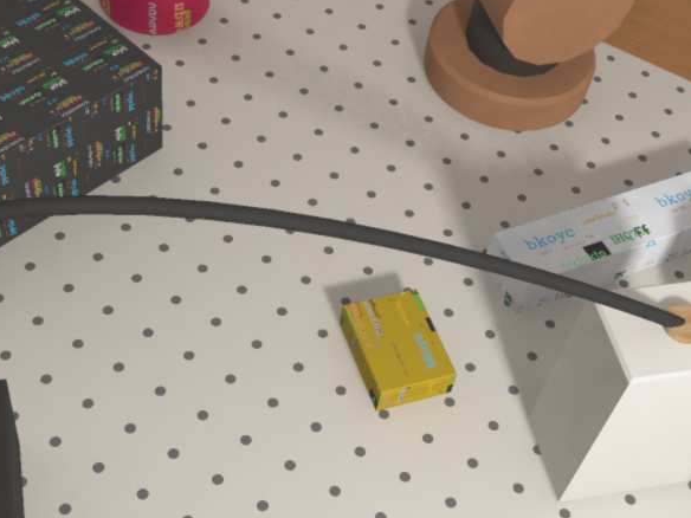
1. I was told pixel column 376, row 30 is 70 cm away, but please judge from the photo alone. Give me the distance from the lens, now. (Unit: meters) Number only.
0.956
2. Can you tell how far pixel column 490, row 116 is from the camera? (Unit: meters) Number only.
0.889
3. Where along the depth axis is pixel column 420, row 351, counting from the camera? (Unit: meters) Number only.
0.735
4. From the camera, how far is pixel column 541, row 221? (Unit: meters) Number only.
0.799
